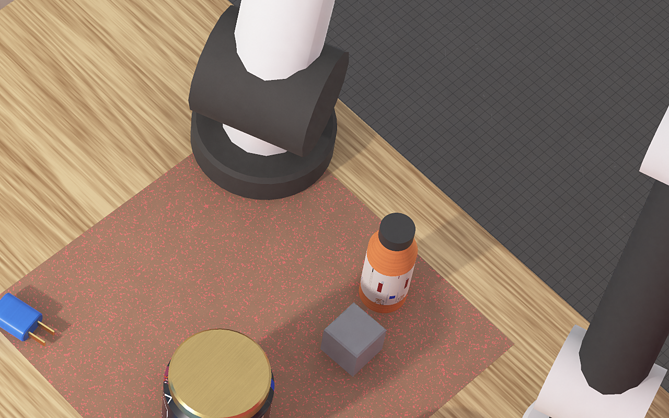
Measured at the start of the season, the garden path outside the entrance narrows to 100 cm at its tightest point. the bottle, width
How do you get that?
Distance from the camera ≈ 175.0 cm
Edges: (365, 256), (413, 268)
Span in pixels = sqrt((413 - 365)^2 + (268 - 256)^2) = 49 px
Focal length ≈ 2060 px
Actual span = distance from the camera * span in pixels / focal length = 175.0 * 49 / 2060 = 4.2 cm
